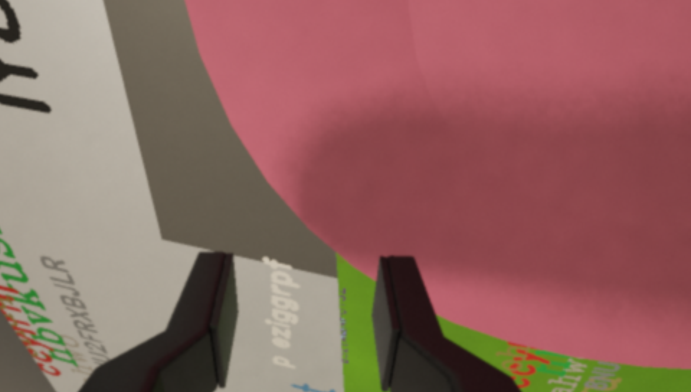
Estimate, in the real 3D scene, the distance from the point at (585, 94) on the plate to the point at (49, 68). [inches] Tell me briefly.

About 6.5 in apart.

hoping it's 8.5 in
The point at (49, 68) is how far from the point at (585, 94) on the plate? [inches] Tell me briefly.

Around 6.5 in.

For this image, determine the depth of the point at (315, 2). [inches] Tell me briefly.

About 4.7 in from the camera.

